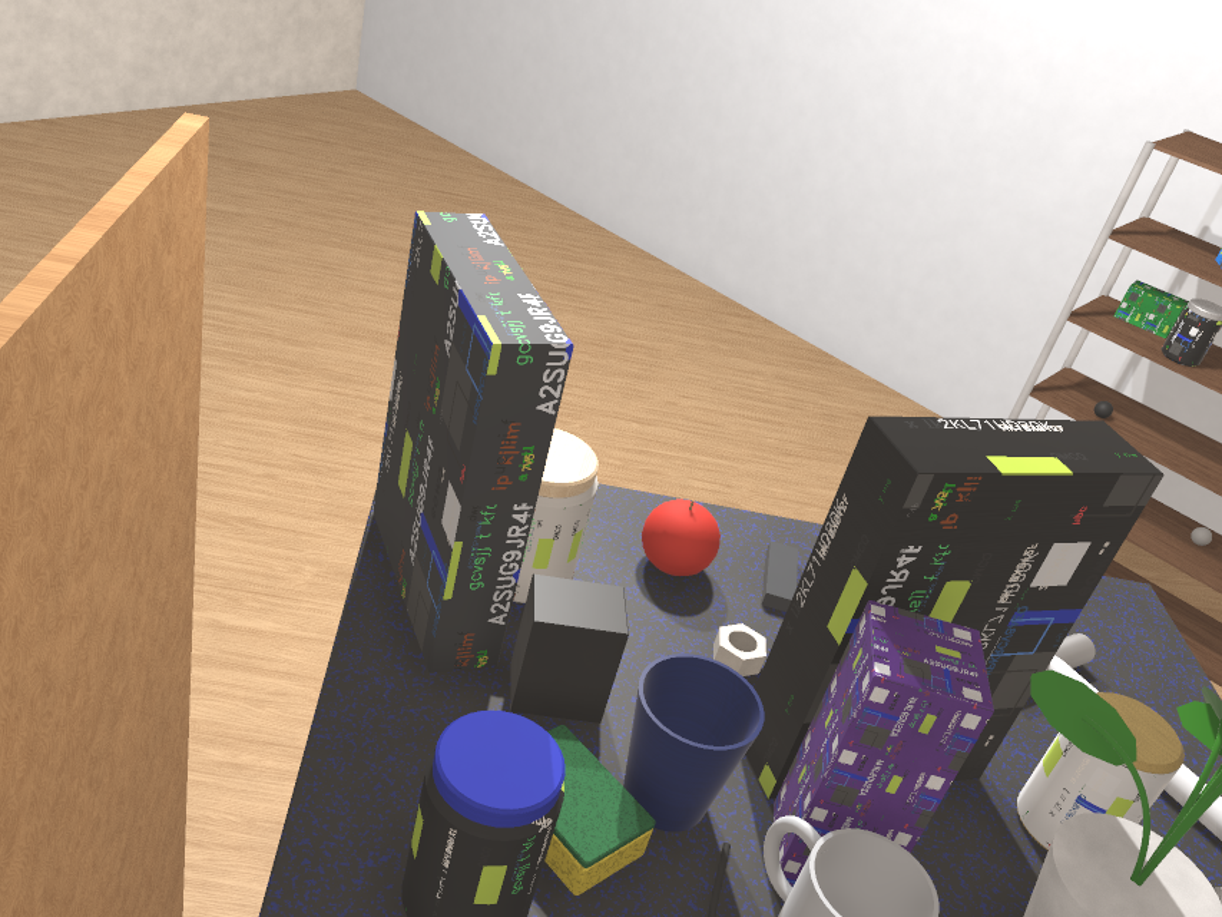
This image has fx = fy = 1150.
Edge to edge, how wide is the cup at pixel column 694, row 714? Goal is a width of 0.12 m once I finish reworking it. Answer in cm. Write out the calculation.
Distance from the camera ≈ 75.1 cm
Opposite edges: (635, 709), (731, 773)
Apparent span = sqrt((731 - 635)^2 + (773 - 709)^2) = 115 px
True span = distance from the camera * apparent span / focal length = 75.1 * 115 / 1150 = 7.5 cm
